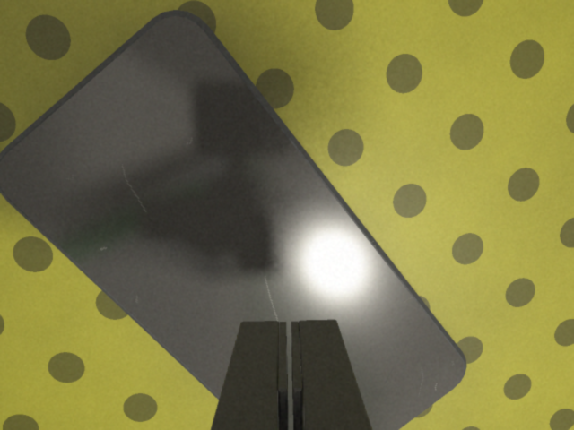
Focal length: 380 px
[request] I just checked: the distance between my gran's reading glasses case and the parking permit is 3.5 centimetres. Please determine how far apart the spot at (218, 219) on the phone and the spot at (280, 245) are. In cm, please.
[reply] approx. 2 centimetres
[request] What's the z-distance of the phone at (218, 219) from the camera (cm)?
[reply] approx. 11.5 centimetres
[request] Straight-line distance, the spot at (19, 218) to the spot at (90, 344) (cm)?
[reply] approx. 4.7 centimetres
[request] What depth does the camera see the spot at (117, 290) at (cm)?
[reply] approx. 11.7 centimetres
